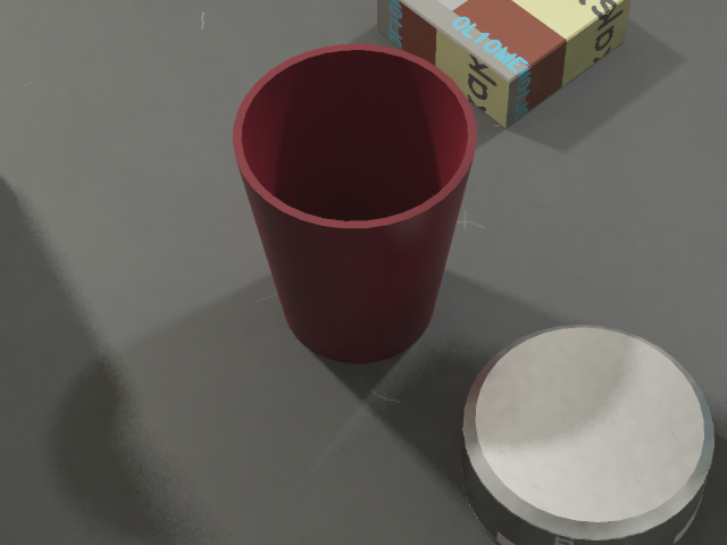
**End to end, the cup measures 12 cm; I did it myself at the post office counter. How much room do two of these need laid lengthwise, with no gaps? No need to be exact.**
It works out to 24 cm.

